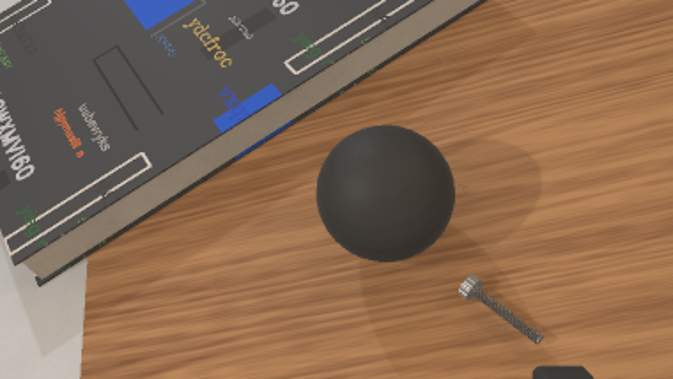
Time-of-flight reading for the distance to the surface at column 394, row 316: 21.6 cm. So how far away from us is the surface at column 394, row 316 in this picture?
21.6 cm
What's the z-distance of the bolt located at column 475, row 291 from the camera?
approximately 21.1 cm
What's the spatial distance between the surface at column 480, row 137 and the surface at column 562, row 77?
approximately 3.5 cm
